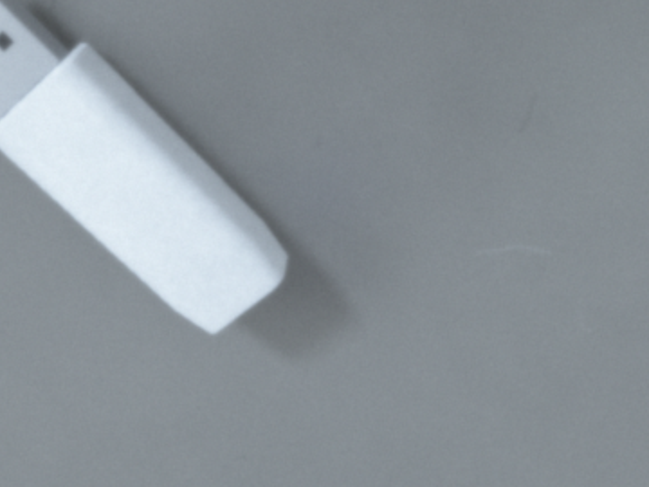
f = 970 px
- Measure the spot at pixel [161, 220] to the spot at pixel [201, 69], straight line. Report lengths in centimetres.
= 2
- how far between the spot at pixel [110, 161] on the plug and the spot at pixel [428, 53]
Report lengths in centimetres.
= 4.3
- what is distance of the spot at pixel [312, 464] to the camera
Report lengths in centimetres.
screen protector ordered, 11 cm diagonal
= 15.8
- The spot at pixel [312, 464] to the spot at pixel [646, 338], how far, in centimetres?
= 5.7
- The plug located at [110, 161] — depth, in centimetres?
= 12.3
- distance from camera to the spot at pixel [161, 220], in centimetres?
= 12.7
